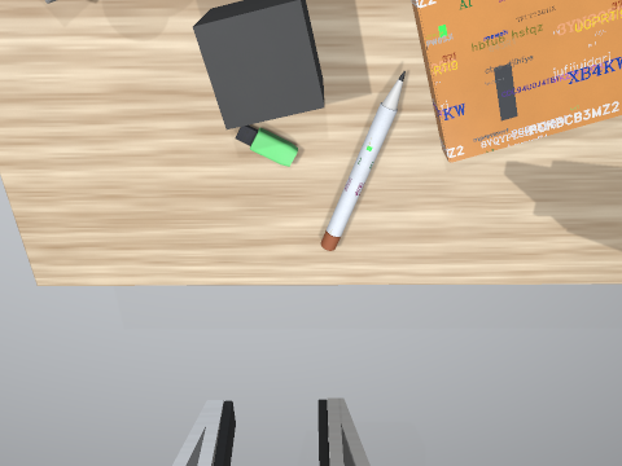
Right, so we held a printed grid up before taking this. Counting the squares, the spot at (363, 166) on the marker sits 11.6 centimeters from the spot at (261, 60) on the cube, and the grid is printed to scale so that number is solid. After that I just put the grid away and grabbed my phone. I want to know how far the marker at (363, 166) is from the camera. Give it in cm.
It's 38.2 centimeters away.

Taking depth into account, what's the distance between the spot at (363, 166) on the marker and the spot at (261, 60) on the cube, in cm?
Straight line: 11.6 centimeters.

